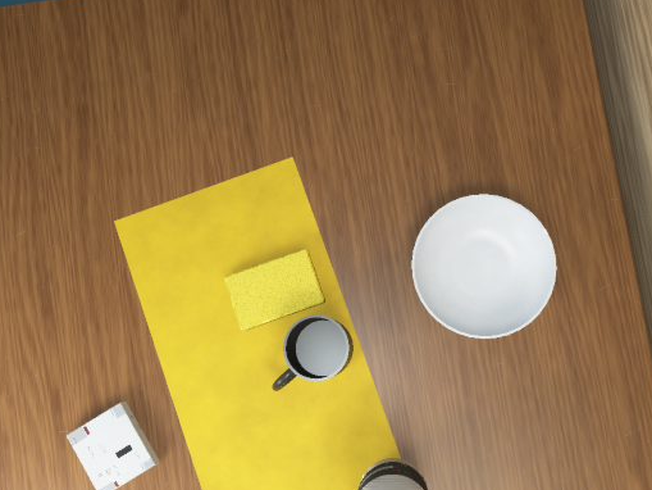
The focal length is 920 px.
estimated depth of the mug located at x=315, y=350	119 cm
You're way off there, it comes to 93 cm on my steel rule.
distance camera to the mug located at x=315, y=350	93 cm
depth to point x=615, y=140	105 cm
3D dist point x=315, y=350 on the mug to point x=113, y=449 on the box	22 cm
